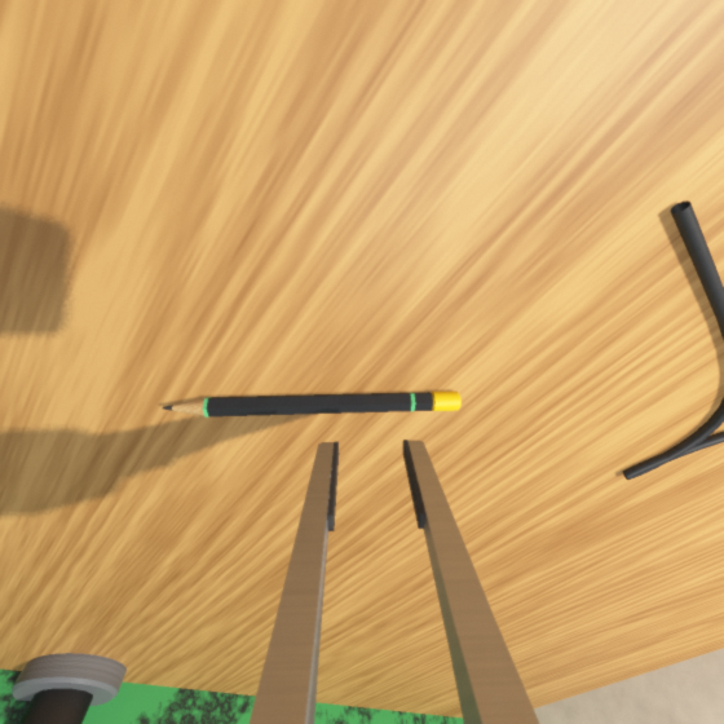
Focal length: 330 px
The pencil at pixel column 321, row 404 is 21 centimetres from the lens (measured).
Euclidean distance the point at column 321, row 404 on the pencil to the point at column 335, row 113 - 15 centimetres
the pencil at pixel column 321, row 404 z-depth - 21 centimetres
